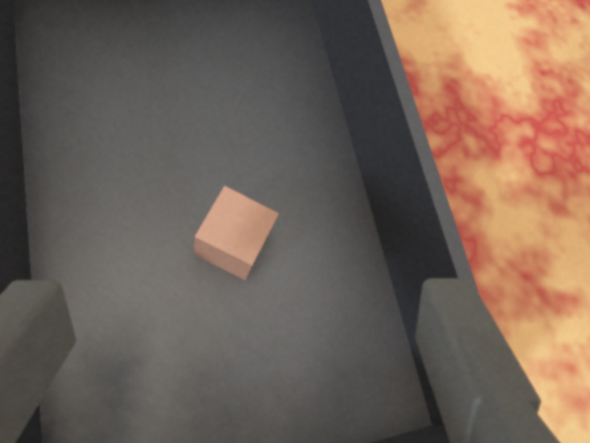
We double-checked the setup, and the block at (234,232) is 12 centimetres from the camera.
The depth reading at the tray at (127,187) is 13.5 centimetres.
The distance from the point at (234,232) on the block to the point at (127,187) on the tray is 3.7 centimetres.
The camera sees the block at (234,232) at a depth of 12 centimetres.
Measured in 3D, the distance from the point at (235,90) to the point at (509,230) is 10.1 centimetres.
